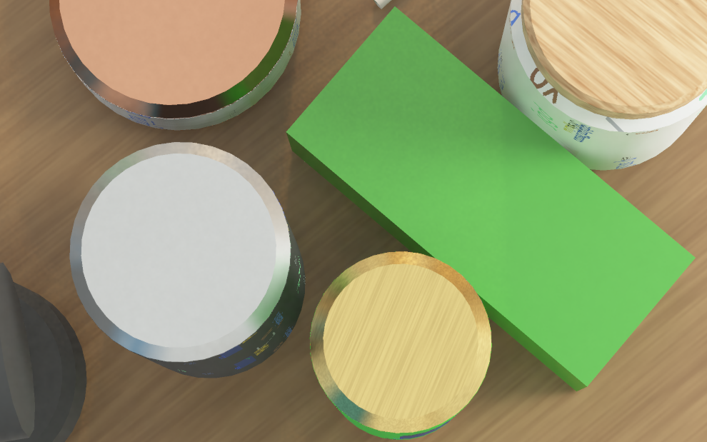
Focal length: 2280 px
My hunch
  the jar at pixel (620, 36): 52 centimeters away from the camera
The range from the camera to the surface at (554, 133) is 75.1 centimeters.
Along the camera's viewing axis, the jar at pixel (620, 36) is 69 centimeters out.
